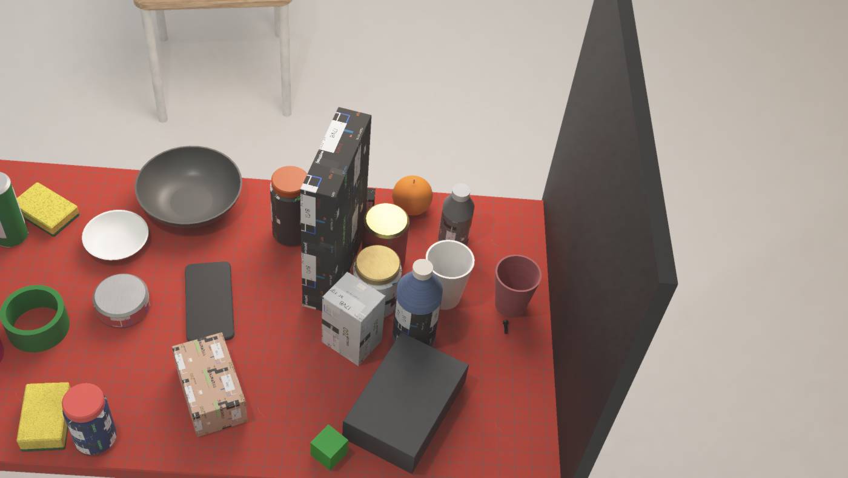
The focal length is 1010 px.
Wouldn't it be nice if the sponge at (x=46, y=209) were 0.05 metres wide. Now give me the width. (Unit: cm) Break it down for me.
Distance ≈ 169.6 cm
Edge pixels: (36, 225), (56, 193)
Span in the image = √((56 − 36)² + (225 − 193)²) = 38 px
Actual span = distance × span in the image ÷ focal length = 169.6 × 38 ÷ 1010 = 6.4 cm
